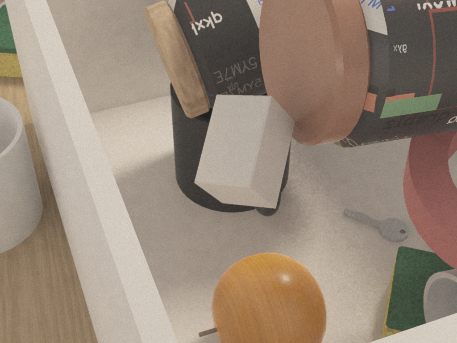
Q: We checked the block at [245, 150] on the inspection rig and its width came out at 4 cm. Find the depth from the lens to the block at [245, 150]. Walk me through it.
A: Actual size ≈ 4.0 cm (from the question)
Opposite edges: (205, 140), (286, 158)
Apparent size = √((286 - 205)² + (158 - 140)²) = 83 px
Focal length ≈ 760 px
Distance from the camera = focal length × actual size / apparent size = 760 × 4.0 / 83 = 36.6 cm
